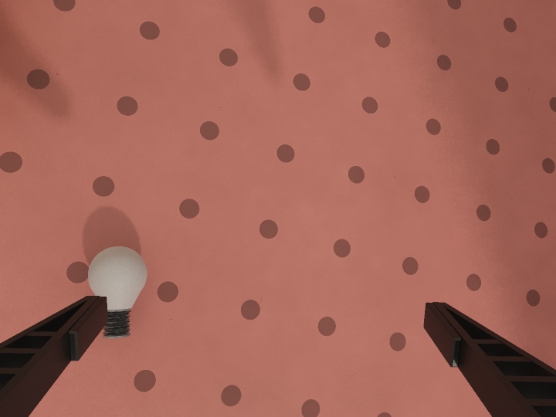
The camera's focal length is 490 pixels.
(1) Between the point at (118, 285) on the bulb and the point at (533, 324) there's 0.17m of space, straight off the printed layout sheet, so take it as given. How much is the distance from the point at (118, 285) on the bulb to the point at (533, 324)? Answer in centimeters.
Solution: 17 cm
